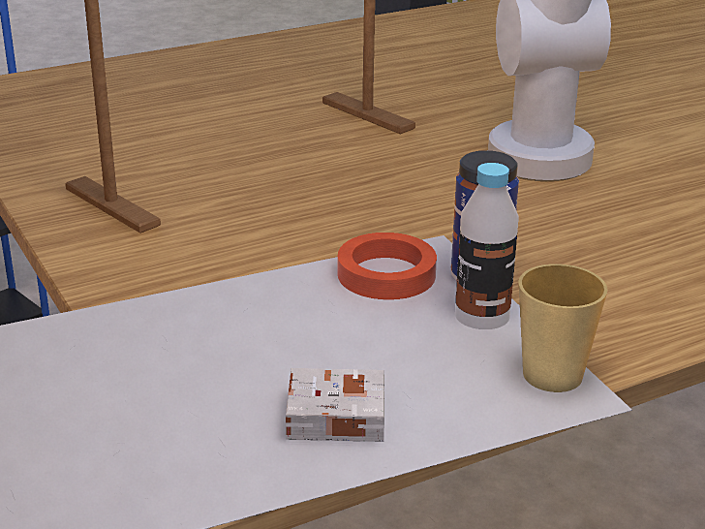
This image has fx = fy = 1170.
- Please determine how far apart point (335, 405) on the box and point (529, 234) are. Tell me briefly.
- I get 43.8 cm.
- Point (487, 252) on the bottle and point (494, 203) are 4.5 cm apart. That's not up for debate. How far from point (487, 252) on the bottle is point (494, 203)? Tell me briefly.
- You said it's 4.5 cm.
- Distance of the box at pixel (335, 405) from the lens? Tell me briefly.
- 93.9 cm.
